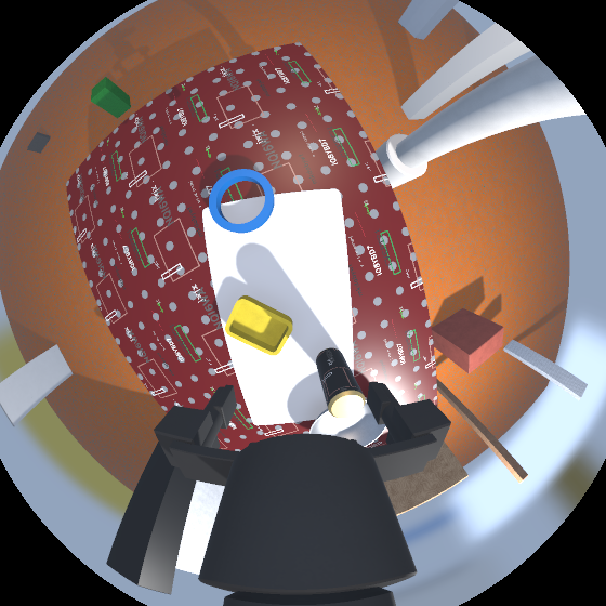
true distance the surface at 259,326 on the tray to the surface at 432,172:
58.9 inches
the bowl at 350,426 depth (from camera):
17.4 inches
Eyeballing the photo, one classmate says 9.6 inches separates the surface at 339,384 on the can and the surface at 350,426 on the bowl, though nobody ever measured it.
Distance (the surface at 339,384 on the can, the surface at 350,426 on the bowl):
10.2 inches
